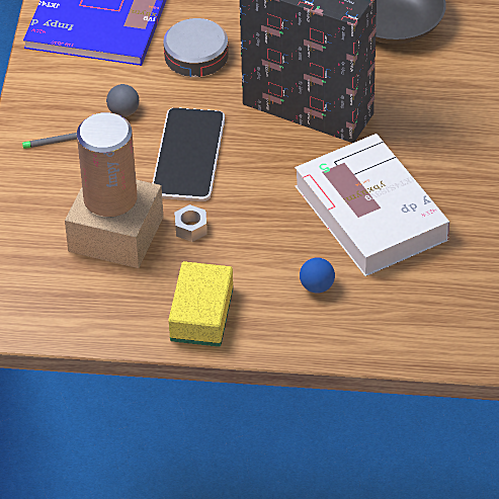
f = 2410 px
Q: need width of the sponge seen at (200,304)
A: 0.07 m.
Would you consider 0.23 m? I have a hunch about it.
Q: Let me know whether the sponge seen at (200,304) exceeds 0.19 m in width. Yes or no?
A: No.
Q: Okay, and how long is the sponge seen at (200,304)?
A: 0.1 m.
